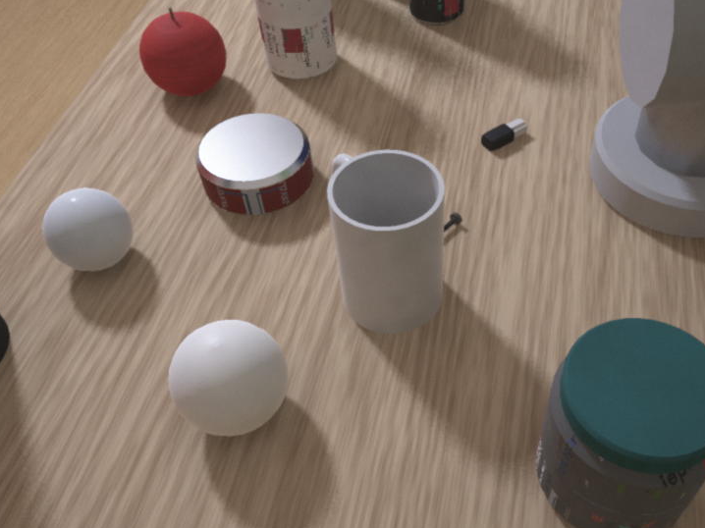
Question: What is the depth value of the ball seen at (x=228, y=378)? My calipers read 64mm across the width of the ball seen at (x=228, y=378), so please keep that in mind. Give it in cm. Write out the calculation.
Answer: Physical size ≈ 6.4 cm (from the question)
Endpoints: (169, 377), (288, 377)
Size in the image = 288 - 169 = 119 px
Focal length ≈ 750 px
Distance = focal length * physical size / size in the image = 750 * 6.4 / 119 = 40.3 cm
